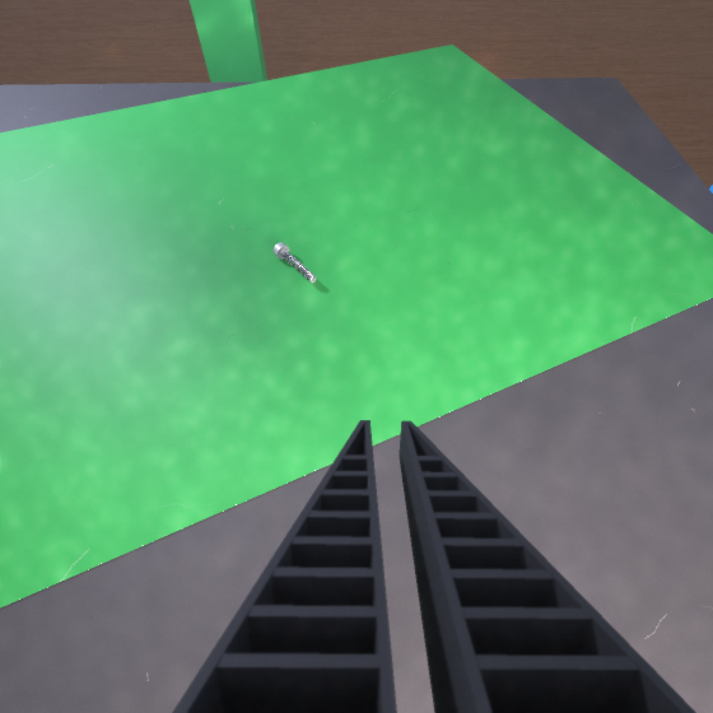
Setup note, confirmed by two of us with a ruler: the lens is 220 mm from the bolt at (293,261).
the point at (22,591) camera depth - 141 mm.
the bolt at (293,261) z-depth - 220 mm.
